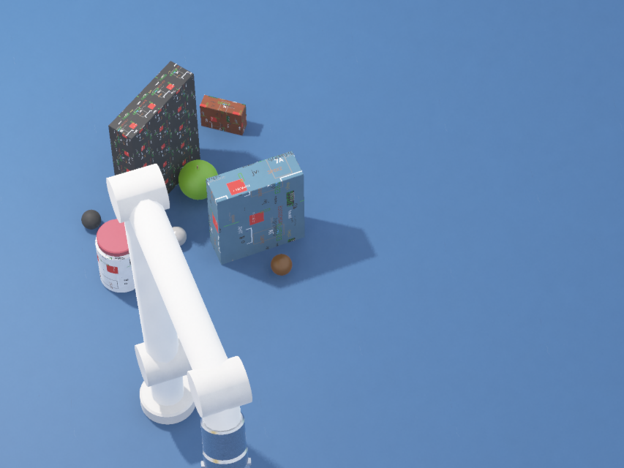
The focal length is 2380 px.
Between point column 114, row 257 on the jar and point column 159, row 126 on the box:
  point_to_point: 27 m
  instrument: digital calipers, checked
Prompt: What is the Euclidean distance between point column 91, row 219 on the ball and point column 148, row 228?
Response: About 73 cm

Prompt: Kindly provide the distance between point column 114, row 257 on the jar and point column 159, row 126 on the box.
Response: I think there's been a mix-up: it looks like 27 cm, not 27 m.

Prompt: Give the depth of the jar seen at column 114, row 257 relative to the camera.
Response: About 458 cm

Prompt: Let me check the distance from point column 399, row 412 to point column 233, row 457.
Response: About 58 cm

